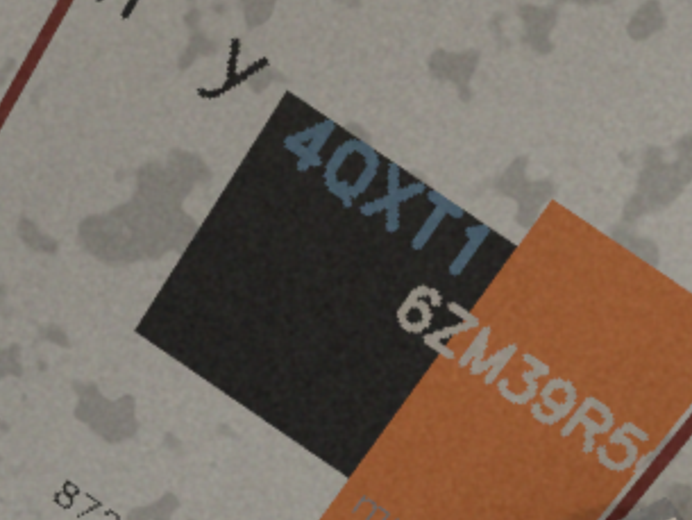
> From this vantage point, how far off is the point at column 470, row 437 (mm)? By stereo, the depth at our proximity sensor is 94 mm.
approximately 148 mm
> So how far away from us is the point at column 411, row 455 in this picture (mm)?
approximately 149 mm
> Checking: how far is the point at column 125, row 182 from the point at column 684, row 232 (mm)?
approximately 73 mm
